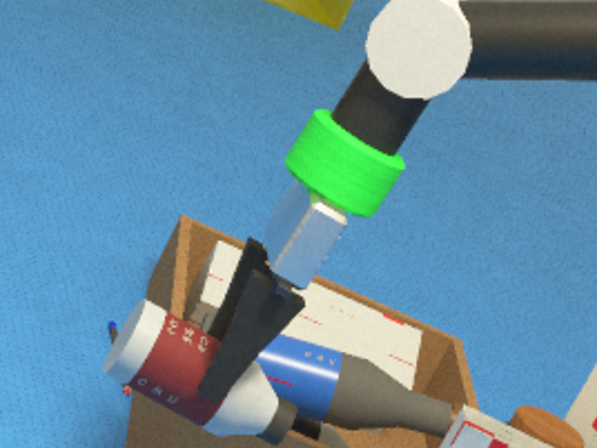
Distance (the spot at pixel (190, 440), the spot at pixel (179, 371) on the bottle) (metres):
0.3
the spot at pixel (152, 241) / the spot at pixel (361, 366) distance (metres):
0.47
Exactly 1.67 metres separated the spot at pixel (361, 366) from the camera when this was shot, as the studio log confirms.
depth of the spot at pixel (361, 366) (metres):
1.67
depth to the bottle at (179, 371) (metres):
1.3
